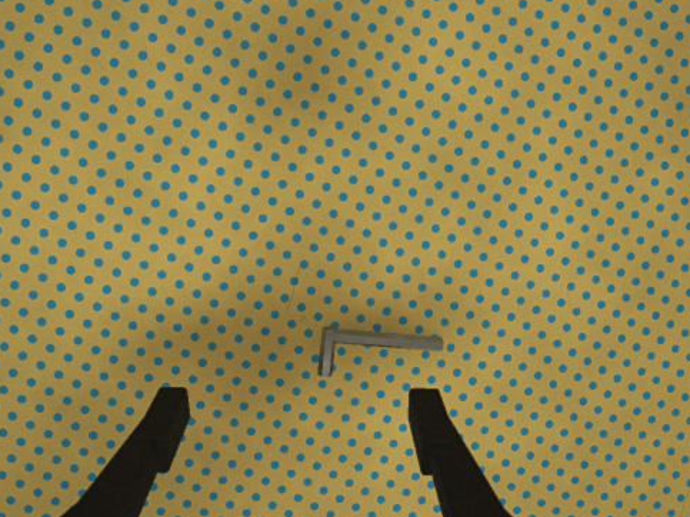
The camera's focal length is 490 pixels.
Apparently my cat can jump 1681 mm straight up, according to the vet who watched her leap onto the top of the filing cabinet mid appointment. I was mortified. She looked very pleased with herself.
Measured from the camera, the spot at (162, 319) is 201 mm away.
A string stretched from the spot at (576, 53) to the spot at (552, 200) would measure 63 mm.
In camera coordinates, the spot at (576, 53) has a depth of 212 mm.
